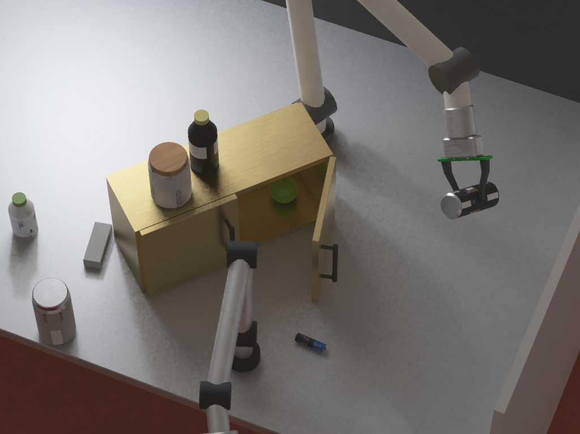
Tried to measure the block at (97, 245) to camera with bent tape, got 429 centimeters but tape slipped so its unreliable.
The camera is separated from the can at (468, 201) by 387 centimeters.
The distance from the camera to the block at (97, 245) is 417 centimeters.
